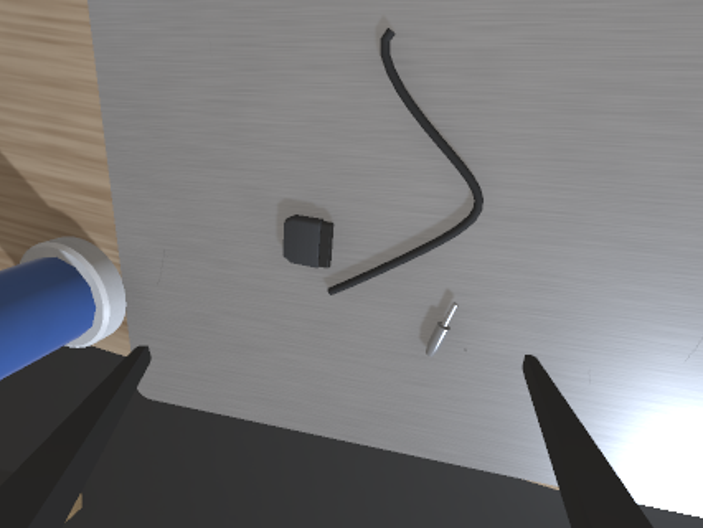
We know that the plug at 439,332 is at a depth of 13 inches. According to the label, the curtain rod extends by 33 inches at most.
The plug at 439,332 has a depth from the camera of 13 inches.
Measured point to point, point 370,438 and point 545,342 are 6 inches apart.
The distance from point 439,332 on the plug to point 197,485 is 70 inches.
